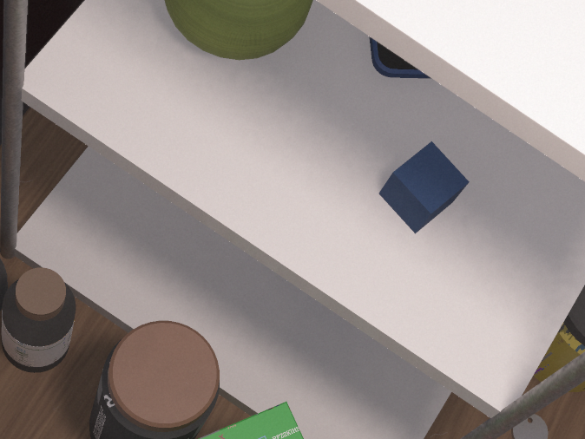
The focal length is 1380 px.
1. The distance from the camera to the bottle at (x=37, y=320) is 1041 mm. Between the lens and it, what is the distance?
You said it's 1041 mm.
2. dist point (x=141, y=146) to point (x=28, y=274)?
200 mm
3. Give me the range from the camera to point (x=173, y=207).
1200 mm from the camera.
